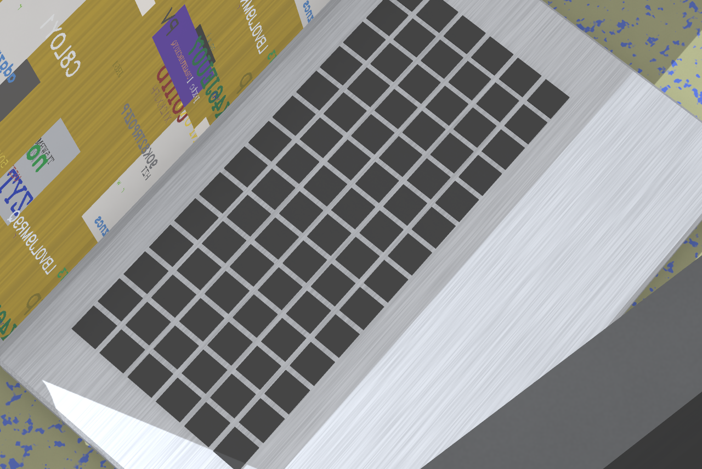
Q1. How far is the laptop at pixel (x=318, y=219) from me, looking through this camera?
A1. 88 cm

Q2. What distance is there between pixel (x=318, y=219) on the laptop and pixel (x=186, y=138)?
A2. 7.9 cm

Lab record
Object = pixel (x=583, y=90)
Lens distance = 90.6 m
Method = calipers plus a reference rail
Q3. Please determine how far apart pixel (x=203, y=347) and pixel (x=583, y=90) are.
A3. 24.2 cm

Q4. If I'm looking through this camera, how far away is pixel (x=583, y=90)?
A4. 90.6 m can't be right. It looks like about 90.6 cm.

